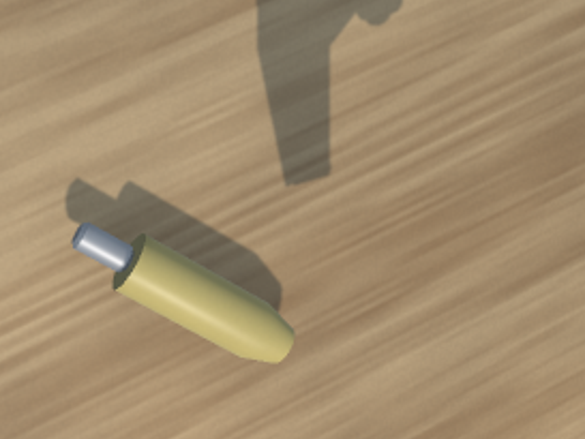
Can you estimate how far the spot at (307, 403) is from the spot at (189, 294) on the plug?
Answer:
Roughly 4 cm
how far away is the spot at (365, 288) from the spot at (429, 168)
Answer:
Roughly 2.8 cm
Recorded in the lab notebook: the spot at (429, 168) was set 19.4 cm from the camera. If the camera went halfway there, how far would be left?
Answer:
9.7 cm
